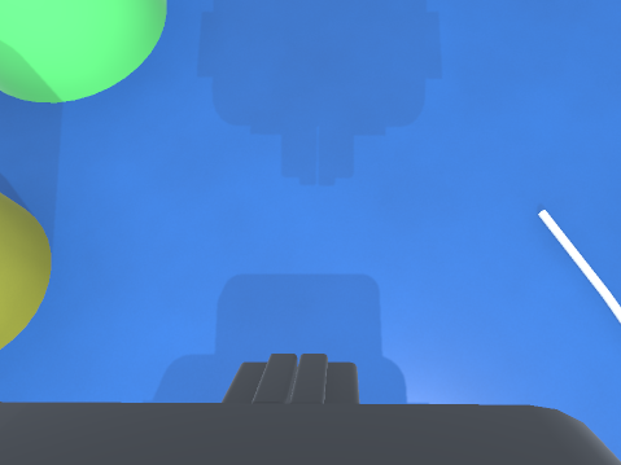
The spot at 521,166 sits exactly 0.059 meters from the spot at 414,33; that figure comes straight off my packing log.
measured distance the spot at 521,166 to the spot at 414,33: 0.059 meters
